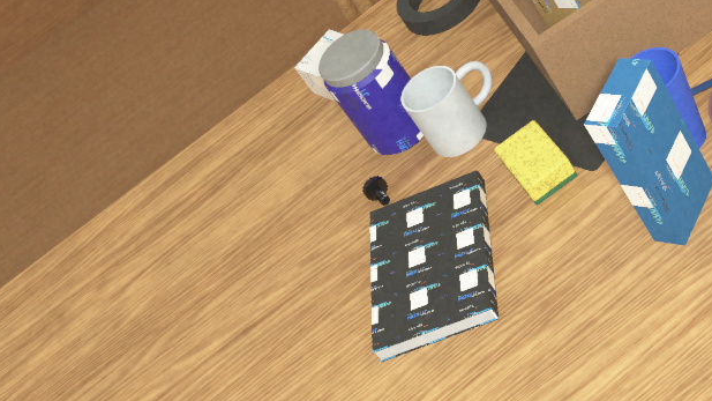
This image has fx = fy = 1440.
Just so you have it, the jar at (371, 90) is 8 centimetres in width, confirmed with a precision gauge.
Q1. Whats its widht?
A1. 8 centimetres

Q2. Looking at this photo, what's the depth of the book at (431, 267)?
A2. 148 centimetres

